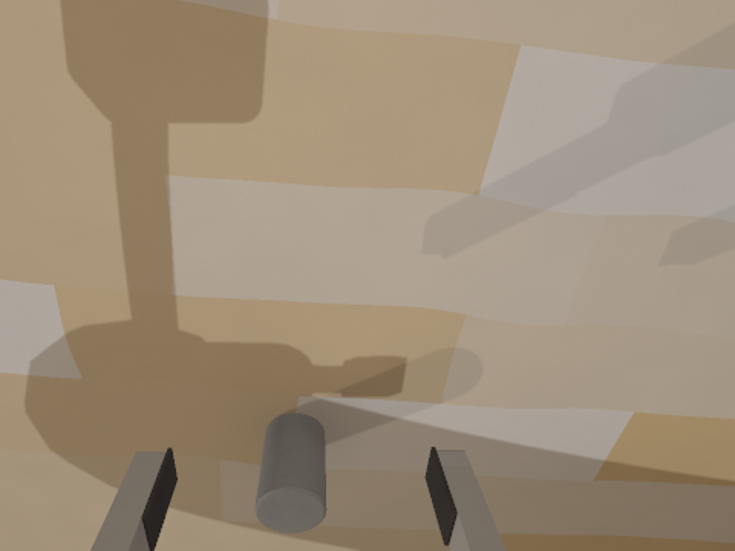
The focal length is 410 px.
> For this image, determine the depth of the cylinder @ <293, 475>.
0.151 metres
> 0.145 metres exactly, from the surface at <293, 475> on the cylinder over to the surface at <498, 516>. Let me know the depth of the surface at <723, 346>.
0.201 metres
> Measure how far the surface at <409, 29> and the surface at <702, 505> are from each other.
0.302 metres
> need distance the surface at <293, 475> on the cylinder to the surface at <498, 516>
0.145 metres
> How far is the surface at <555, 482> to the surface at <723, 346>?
0.105 metres
